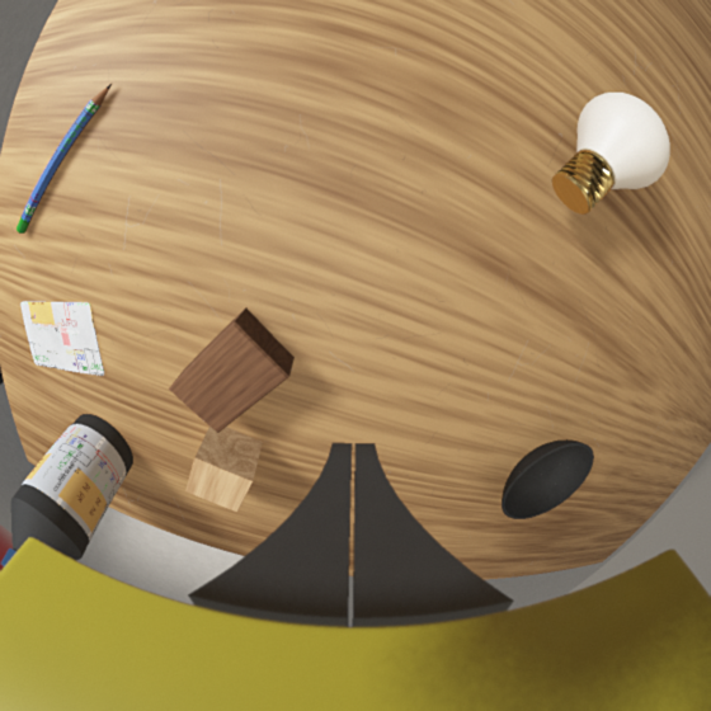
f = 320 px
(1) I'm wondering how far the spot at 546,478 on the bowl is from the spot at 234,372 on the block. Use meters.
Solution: About 0.273 m
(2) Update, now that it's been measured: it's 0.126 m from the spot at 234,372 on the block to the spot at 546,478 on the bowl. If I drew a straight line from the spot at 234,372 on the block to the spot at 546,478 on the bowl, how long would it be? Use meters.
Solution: 0.126 m
